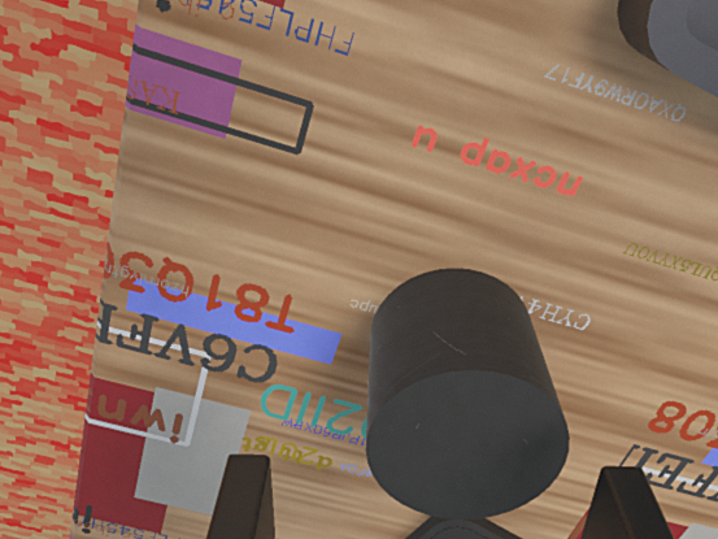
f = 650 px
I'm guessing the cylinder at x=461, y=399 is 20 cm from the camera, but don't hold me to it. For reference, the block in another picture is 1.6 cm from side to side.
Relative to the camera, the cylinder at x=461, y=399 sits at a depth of 15 cm.
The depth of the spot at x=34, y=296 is 117 cm.
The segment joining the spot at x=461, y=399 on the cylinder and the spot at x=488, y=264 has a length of 5 cm.
